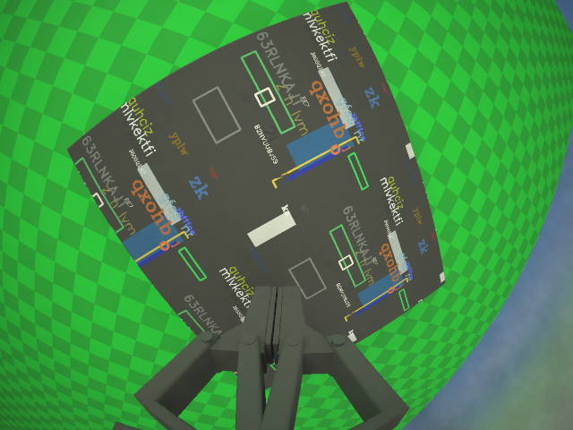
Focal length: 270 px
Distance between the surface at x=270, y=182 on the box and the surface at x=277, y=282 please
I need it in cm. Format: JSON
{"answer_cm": 4.9}
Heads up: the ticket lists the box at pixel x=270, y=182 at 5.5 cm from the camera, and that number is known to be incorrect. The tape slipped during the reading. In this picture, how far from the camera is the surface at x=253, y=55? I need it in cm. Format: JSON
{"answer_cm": 10}
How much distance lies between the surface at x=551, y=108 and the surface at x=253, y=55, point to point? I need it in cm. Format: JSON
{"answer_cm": 31}
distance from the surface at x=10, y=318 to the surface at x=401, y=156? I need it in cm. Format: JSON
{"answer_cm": 29.9}
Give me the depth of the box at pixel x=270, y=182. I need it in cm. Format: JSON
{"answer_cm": 11.6}
